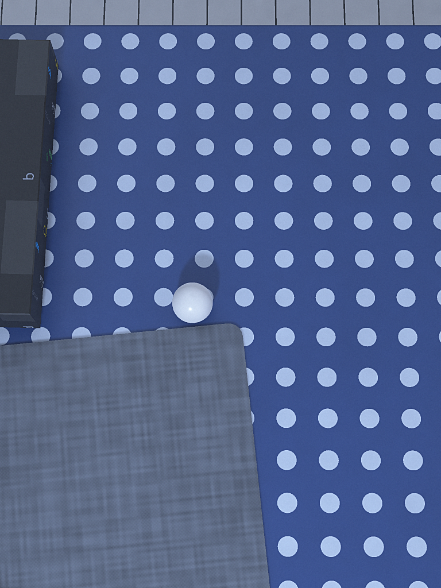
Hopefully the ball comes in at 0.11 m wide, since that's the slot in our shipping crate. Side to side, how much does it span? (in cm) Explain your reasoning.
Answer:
Distance from the camera ≈ 65.0 cm
Edge pixels: (172, 302), (212, 302)
Apparent size = 212 - 172 = 40 px
Focal length ≈ 1070 px
Actual size = distance from the camera × apparent size / focal length = 65.0 × 40 / 1070 = 2.4 cm
